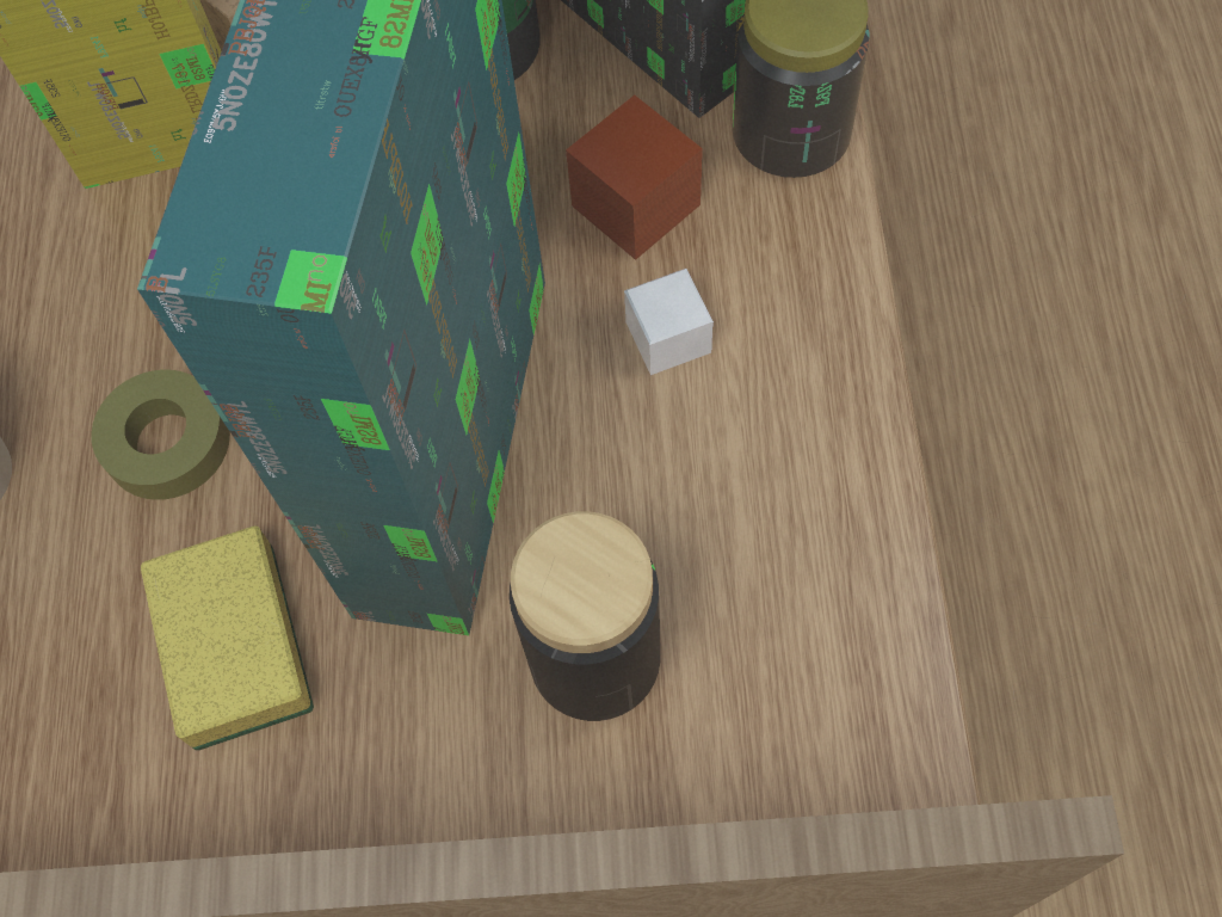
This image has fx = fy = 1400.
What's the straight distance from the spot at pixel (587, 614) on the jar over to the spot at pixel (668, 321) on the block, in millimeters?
206 mm.
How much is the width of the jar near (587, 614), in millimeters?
61 mm.
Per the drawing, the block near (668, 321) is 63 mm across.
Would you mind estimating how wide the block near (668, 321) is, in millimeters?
63 mm.
